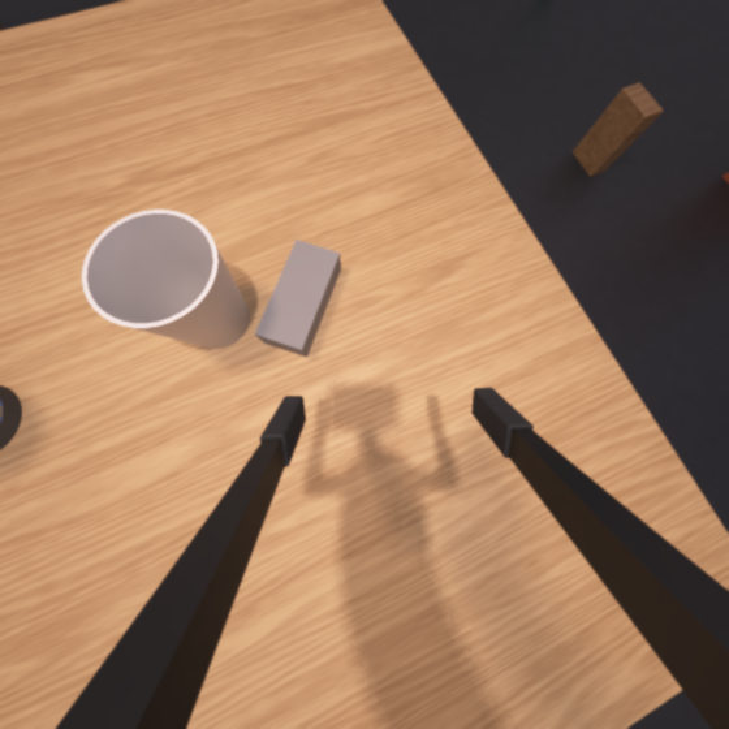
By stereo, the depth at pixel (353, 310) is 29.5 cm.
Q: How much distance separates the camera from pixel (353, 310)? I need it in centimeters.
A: 29.5 cm
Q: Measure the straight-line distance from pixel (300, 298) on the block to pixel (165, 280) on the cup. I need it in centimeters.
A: 11.7 cm
